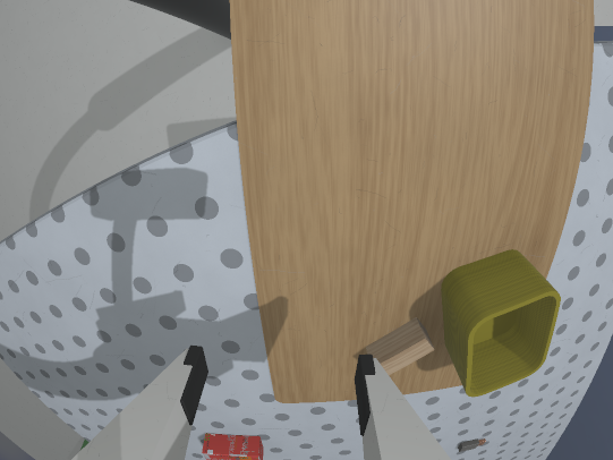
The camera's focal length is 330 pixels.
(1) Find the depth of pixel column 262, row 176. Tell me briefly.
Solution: It's 18 cm away.
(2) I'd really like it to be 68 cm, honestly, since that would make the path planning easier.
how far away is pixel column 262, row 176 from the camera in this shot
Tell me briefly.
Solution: Close to 18 cm.
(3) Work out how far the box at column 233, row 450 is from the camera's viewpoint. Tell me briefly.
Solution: The depth is 29.1 cm.
